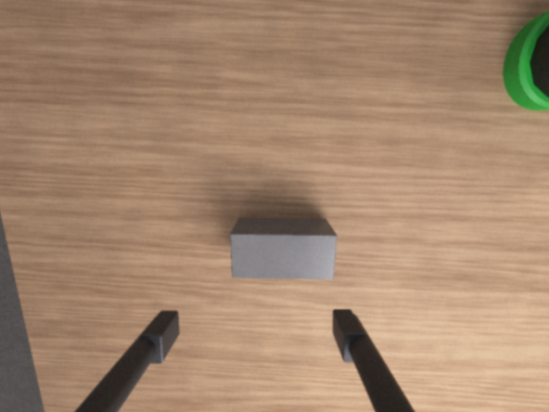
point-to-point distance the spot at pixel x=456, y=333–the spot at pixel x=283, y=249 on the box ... 0.27 m
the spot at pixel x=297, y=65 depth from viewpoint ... 0.251 m
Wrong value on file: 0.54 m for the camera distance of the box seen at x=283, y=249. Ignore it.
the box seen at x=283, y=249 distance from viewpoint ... 0.238 m
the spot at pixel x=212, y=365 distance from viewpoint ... 0.337 m
